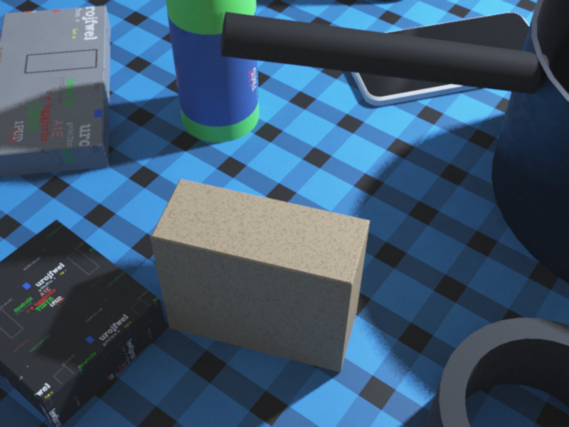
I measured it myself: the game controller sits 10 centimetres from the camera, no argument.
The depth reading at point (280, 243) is 35.8 centimetres.
